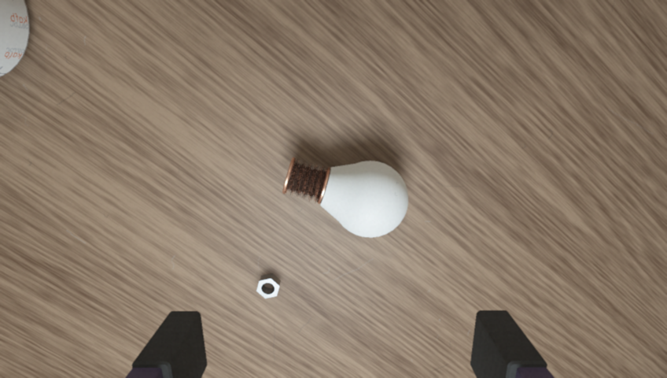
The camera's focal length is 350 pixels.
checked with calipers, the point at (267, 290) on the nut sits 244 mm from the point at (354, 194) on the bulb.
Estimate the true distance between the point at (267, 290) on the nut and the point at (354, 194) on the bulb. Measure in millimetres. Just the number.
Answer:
244
